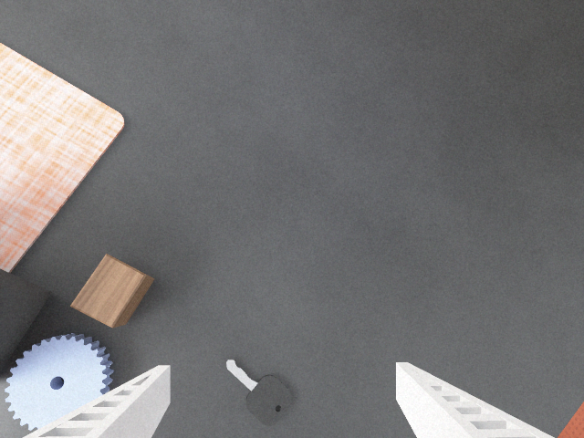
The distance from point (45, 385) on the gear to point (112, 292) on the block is 0.064 metres.
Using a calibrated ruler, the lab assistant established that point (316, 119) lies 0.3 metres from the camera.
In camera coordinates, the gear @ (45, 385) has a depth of 0.205 metres.
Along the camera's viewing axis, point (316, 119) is 0.3 metres out.
